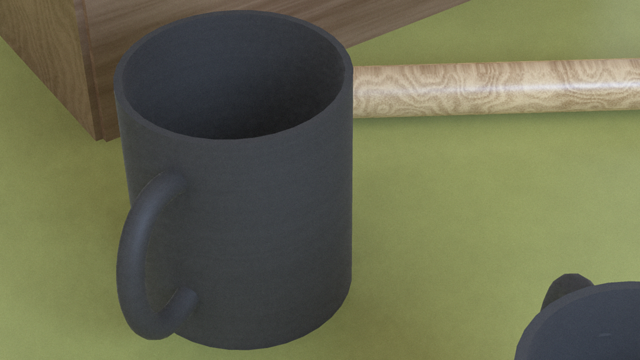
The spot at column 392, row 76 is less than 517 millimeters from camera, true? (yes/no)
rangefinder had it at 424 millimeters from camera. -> yes
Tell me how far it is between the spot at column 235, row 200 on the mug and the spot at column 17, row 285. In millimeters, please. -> ~95 millimeters
